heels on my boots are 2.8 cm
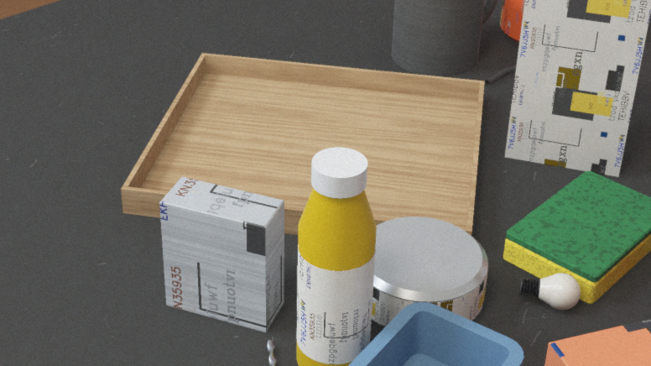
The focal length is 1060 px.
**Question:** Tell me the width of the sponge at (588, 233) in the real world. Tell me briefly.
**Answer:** The physical width of the sponge at (588, 233) comes out to 7.4 cm.

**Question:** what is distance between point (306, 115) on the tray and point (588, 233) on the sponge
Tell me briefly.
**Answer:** The distance from point (306, 115) on the tray to point (588, 233) on the sponge is 26.6 cm.

